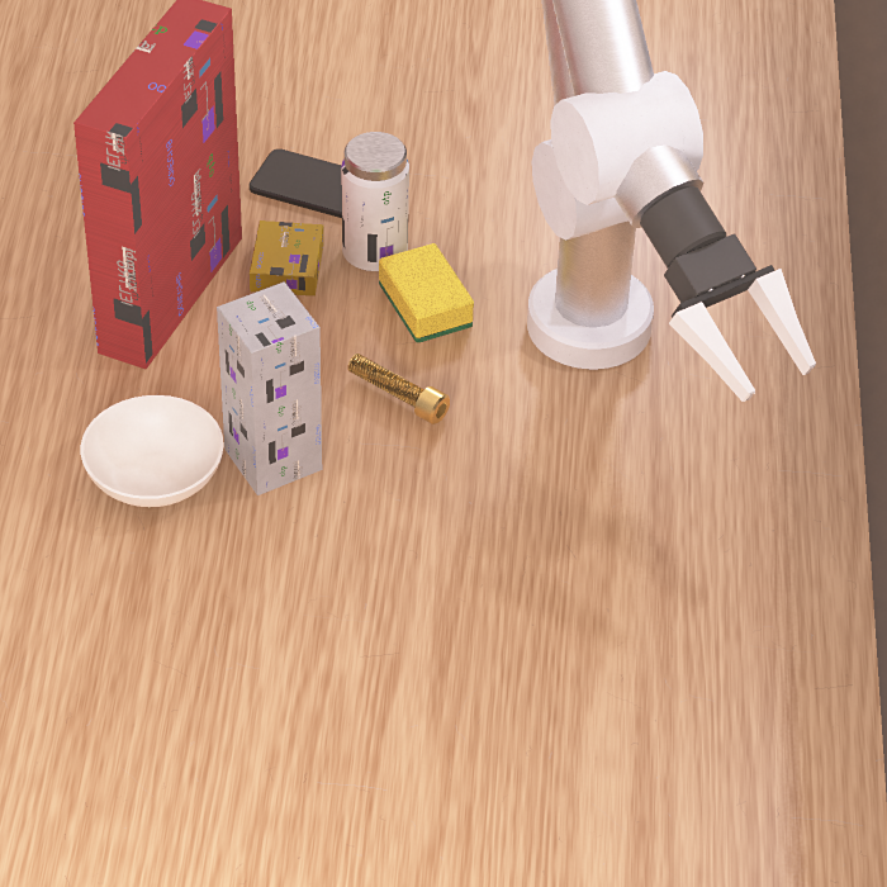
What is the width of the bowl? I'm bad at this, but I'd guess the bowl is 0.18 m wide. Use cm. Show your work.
Distance: about 232.8 cm
Edges: (81, 451), (222, 451)
Span in the image = 222 - 81 = 141 px
Focal length: about 2540 px
Physical span = distance * span in the image / focal length = 232.8 * 141 / 2540 = 12.9 cm
